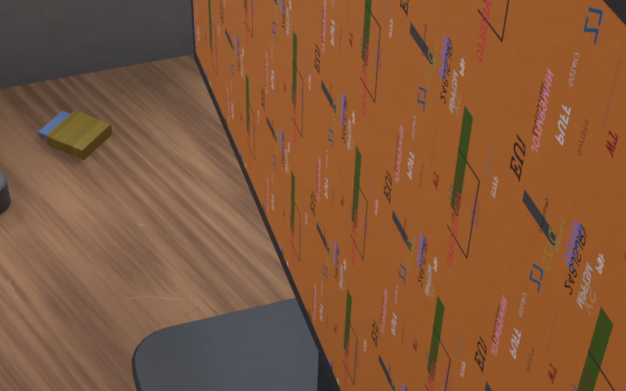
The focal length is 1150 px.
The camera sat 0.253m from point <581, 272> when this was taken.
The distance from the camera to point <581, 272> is 0.253m.
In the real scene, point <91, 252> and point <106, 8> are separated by 0.19m, point to point.
